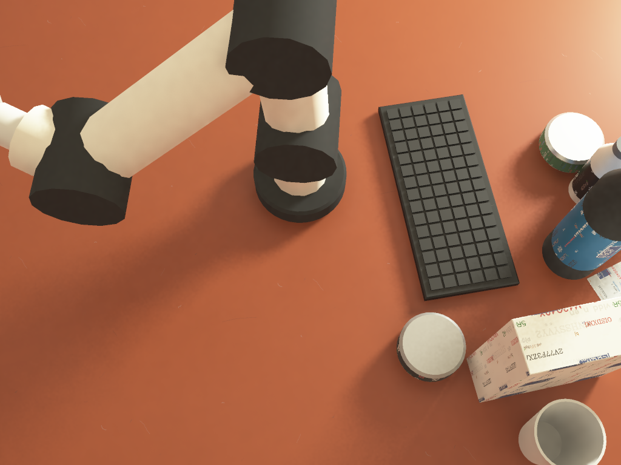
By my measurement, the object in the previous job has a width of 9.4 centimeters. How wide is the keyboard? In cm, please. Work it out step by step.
Distance from the camera ≈ 95.2 cm
Opposite edges: (401, 207), (490, 185)
Apparent size = √((490 - 401)² + (207 - 185)²) = 92 px
Focal length ≈ 680 px
Physical size = distance from the camera · apparent size / focal length = 95.2 · 92 / 680 = 12.9 cm
